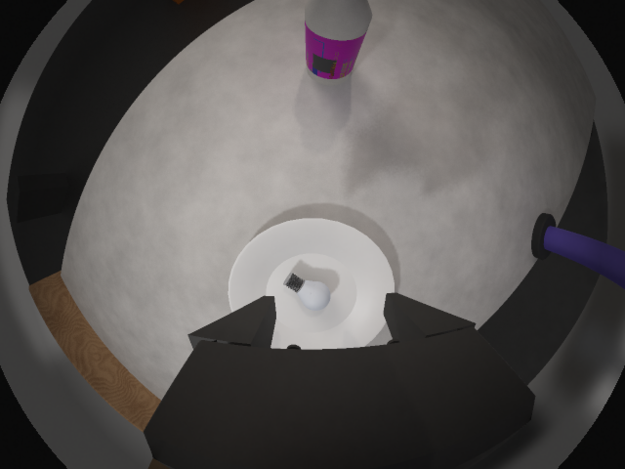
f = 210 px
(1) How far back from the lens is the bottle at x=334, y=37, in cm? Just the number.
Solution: 11
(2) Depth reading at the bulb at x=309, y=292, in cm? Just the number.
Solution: 21
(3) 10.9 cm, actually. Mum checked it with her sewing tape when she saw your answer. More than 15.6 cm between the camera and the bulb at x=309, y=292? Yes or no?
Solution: No
